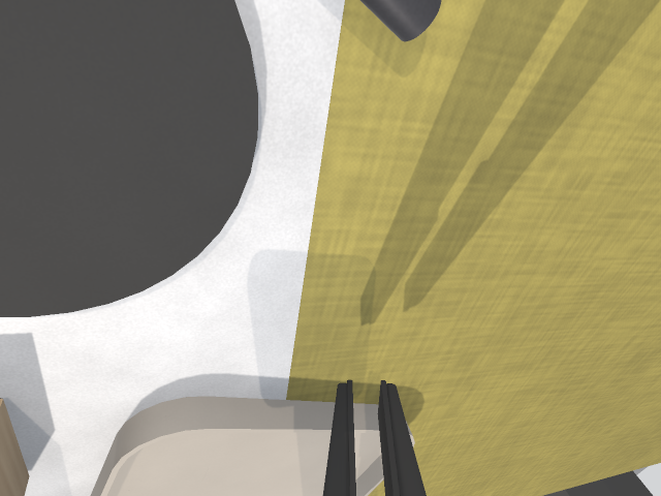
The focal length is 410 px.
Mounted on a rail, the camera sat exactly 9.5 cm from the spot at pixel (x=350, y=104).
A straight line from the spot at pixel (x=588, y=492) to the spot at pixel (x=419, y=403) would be 106.1 cm long.
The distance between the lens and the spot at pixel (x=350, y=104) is 9.5 cm.
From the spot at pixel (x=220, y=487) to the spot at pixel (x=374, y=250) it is 13.6 cm.
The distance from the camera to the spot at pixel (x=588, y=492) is 95.5 cm.
